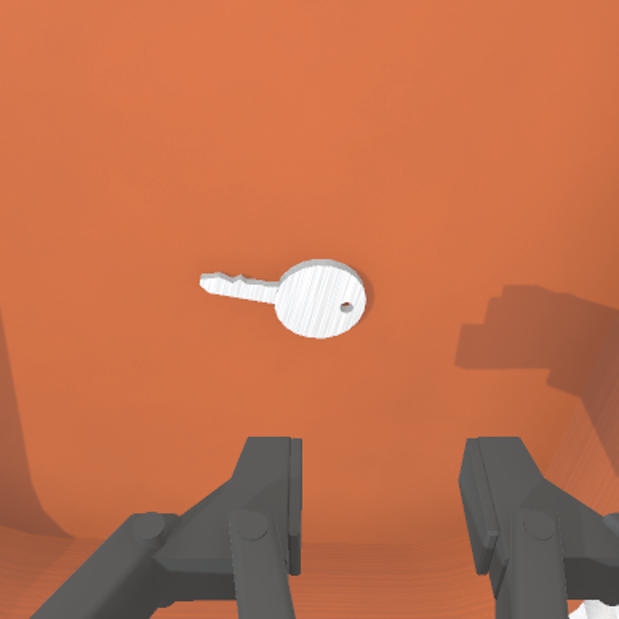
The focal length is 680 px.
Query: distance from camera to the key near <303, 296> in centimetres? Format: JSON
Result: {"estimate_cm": 19.9}
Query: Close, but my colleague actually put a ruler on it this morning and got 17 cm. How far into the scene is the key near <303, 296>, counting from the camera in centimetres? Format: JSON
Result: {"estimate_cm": 17}
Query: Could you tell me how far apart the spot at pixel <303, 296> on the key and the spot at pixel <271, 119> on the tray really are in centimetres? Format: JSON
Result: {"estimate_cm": 4.6}
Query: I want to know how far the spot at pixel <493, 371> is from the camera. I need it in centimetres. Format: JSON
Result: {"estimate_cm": 19.3}
